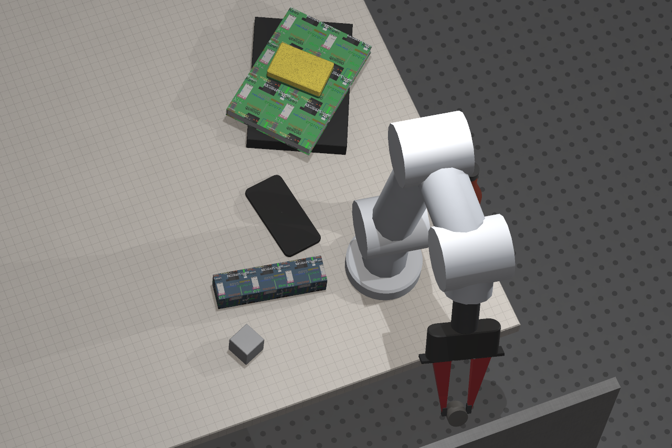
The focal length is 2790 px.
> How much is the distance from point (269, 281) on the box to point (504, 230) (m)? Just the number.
0.64
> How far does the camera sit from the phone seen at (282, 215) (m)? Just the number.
4.85
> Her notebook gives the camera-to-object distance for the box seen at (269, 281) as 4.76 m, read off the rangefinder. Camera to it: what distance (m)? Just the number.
4.76
